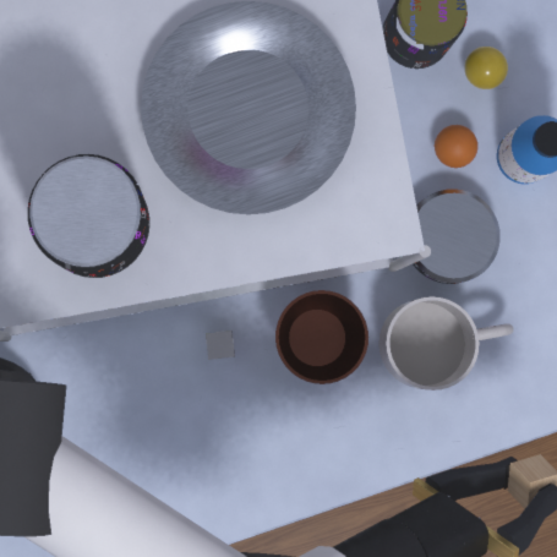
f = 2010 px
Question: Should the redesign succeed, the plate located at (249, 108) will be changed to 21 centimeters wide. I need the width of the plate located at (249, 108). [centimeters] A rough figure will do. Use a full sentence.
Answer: For the plate located at (249, 108), the width is 17 centimeters.

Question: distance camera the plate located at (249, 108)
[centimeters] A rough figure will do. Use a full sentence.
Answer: The z-distance from the camera to the plate located at (249, 108) is 159 centimeters.

